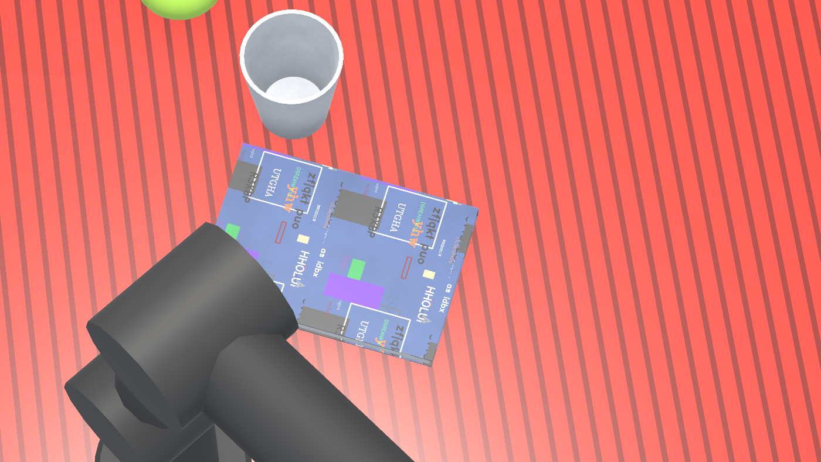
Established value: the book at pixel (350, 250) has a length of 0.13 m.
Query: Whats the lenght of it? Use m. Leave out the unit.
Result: 0.13
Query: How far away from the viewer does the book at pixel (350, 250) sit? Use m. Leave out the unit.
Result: 1.65
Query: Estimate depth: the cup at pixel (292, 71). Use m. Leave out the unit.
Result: 1.69
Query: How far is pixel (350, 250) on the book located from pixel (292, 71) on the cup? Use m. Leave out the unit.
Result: 0.11
